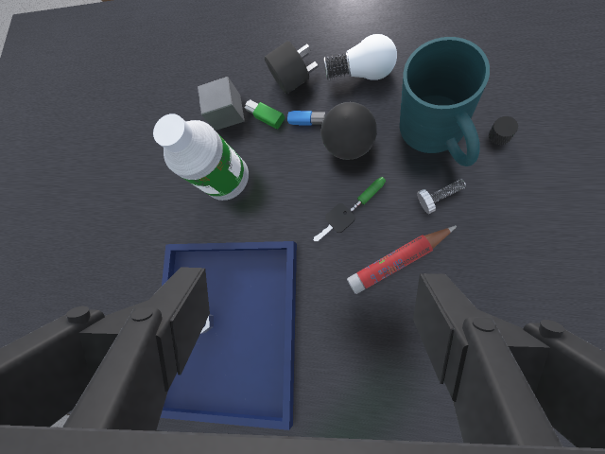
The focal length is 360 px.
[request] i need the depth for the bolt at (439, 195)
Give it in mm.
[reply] about 343 millimetres
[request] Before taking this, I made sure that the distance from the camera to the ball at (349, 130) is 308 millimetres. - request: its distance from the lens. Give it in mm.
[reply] 308 millimetres
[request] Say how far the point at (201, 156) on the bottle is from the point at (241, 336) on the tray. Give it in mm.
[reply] about 169 millimetres
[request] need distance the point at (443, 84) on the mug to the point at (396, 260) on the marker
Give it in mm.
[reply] about 168 millimetres
